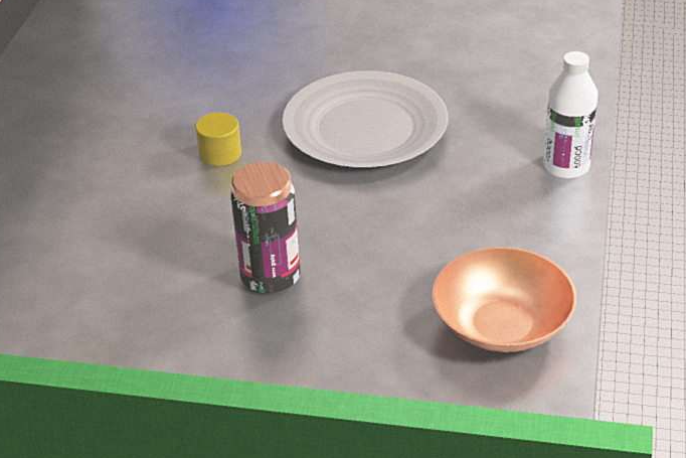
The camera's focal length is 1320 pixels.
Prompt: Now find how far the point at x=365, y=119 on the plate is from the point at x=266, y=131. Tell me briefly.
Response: Estimated: 0.4 ft.

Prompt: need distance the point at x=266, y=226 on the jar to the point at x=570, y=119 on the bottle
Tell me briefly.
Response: About 1.4 ft, straight-line.

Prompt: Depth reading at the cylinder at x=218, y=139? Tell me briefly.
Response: Close to 5.5 ft.

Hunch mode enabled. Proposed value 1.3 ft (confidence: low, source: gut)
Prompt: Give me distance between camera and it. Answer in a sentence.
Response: The depth is 5.5 ft.

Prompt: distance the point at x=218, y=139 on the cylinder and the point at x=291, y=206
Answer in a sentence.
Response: I'd say 0.9 ft.

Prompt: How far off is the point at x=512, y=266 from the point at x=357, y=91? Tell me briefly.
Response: Just about 1.4 ft.

